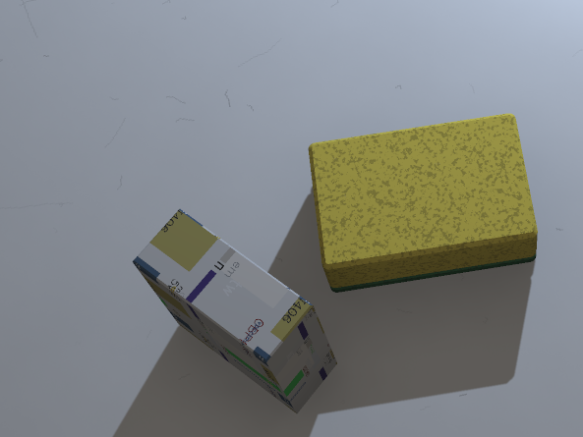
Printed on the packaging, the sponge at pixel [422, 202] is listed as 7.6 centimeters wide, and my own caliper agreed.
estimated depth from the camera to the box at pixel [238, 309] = 40.7 centimeters
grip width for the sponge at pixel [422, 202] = 7.6 centimeters
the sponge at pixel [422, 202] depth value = 46.4 centimeters
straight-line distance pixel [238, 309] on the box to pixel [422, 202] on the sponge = 8.5 centimeters
